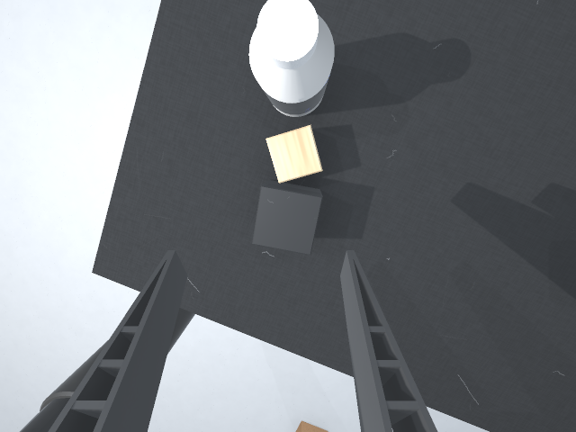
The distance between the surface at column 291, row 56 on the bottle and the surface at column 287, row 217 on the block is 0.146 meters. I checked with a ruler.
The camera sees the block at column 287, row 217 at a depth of 0.274 meters.
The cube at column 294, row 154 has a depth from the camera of 0.275 meters.
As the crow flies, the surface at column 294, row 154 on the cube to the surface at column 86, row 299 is 1.838 meters.
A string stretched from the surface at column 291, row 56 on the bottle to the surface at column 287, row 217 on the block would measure 0.146 meters.
